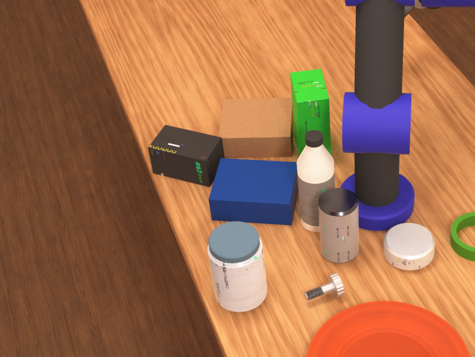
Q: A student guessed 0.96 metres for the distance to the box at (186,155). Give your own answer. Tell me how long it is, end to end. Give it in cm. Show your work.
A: Depth ≈ 180.9 cm
Opposite edges: (149, 146), (218, 163)
Size in pixels = √((218 − 149)² + (163 − 146)²) = 71 px
Focal length ≈ 960 px
Real size = depth × size in pixels / focal length = 180.9 × 71 / 960 = 13.4 cm
